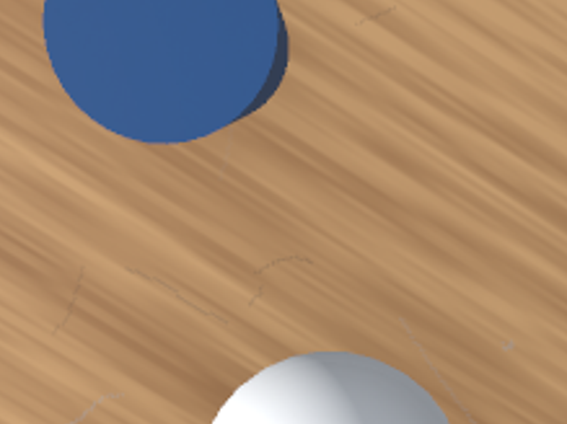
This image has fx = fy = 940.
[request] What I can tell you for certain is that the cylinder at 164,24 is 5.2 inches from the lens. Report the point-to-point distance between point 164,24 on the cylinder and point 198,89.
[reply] 0.4 inches
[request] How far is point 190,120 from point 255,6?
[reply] 0.7 inches
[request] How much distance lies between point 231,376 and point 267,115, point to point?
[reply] 2.4 inches
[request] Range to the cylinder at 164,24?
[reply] 5.2 inches
